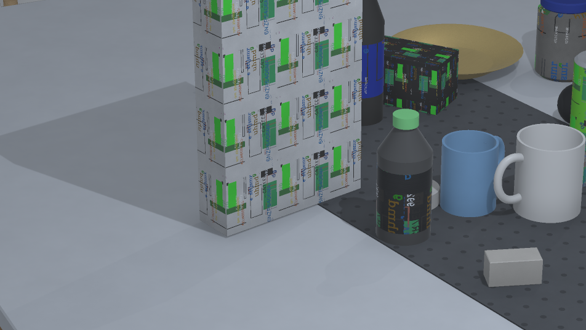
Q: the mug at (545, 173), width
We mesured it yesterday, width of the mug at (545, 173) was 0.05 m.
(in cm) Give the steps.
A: True size ≈ 5.0 cm (as stated)
Answer: 5.0 cm
